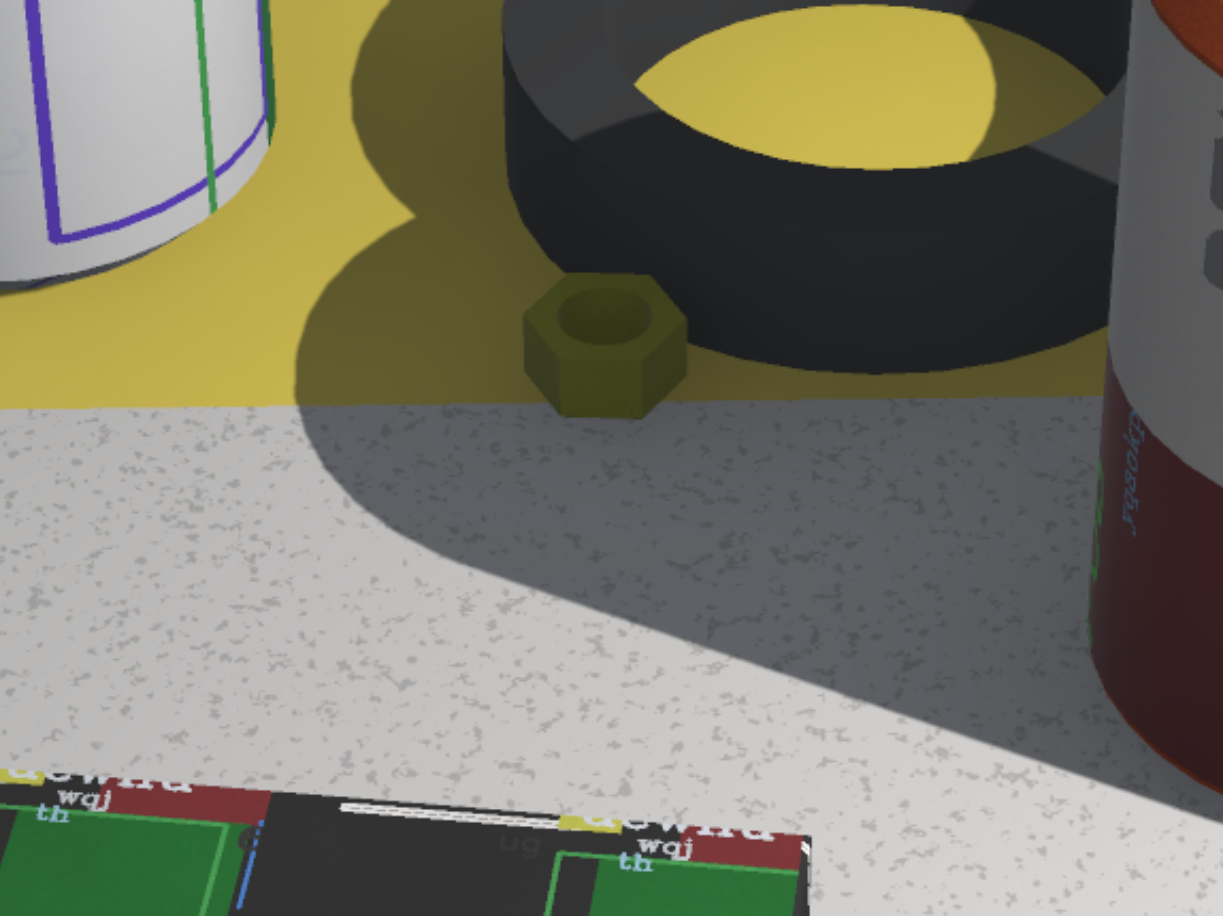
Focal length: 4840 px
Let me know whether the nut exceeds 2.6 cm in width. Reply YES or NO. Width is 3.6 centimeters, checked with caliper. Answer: YES
